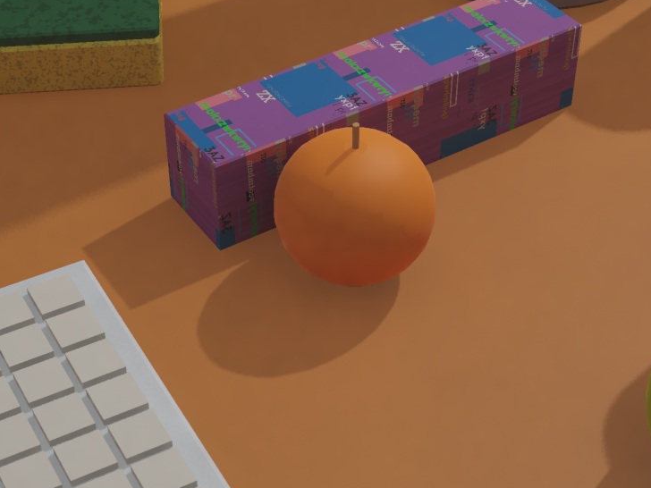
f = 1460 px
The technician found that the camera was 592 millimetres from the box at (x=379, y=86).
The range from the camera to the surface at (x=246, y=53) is 688 millimetres.
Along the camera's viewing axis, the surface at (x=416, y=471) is 496 millimetres out.
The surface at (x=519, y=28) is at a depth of 624 millimetres.
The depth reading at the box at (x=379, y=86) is 592 millimetres.
